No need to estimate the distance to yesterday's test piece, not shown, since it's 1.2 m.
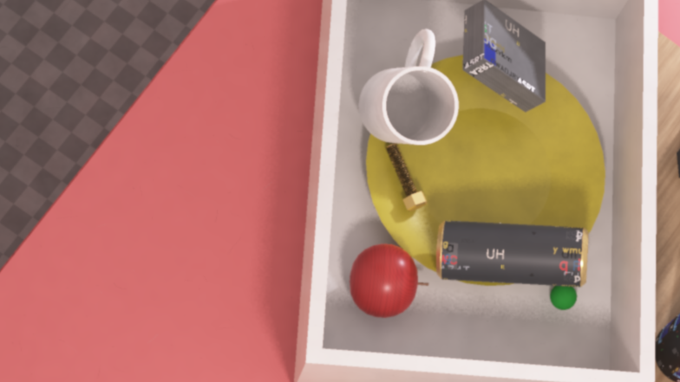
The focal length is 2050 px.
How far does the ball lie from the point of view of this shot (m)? About 1.87 m from the camera.
